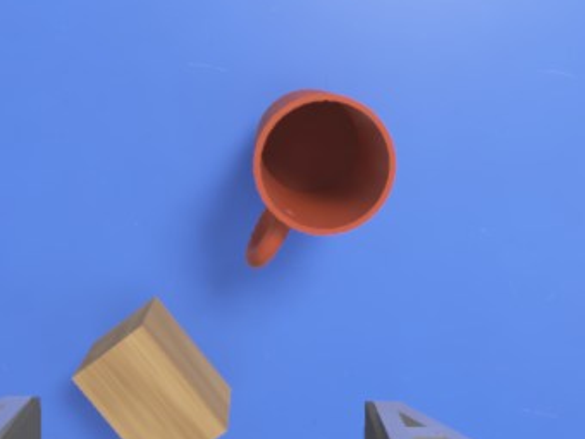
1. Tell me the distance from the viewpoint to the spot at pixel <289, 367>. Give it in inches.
19.1
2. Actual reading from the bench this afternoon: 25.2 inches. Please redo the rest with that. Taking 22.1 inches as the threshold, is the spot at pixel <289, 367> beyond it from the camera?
Yes.
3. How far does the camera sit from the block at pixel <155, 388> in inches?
22
